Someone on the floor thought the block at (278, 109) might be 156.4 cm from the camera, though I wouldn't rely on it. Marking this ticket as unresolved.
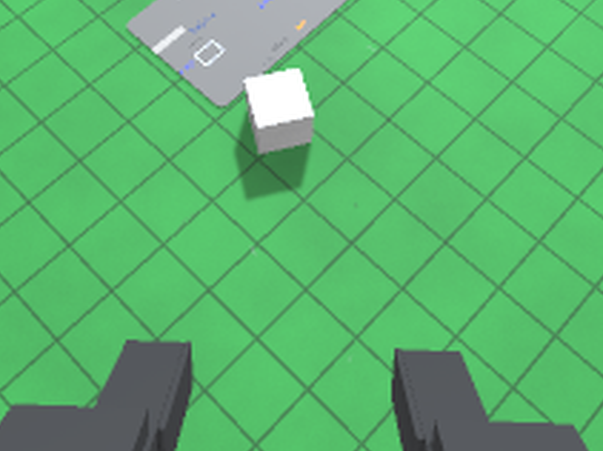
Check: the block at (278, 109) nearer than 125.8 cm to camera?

yes

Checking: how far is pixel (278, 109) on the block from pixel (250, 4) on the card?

6.2 cm

